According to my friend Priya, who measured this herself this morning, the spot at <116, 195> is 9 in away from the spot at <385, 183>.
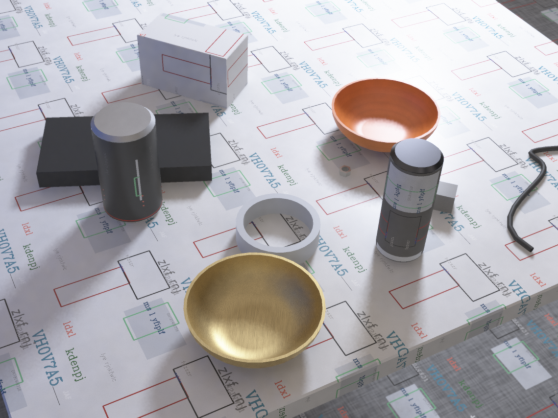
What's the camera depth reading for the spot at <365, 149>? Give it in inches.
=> Approximately 31.6 in.
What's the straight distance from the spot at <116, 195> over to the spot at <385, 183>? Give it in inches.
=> 9 in.
